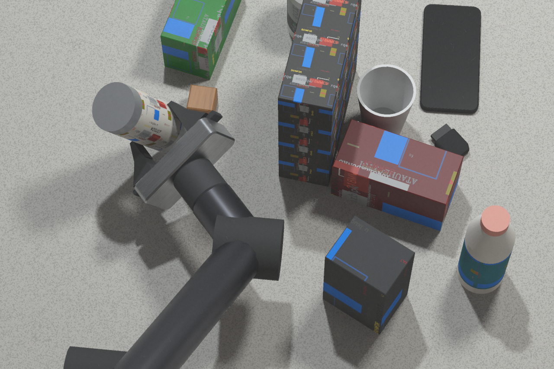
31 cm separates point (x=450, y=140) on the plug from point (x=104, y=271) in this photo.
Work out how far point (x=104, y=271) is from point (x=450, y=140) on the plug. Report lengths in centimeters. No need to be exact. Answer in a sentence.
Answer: It comes to 31 cm.
